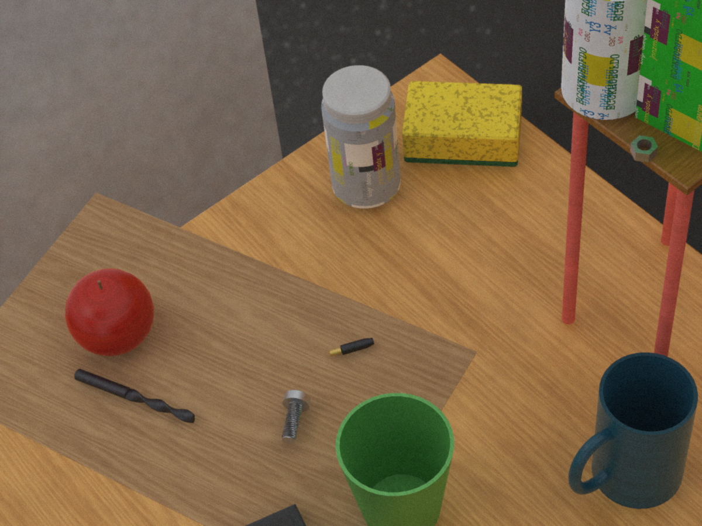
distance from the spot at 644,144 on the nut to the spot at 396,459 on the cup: 33.6 cm.
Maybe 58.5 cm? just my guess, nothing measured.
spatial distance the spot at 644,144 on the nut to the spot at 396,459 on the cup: 33.6 cm.
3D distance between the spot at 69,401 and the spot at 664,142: 56 cm.
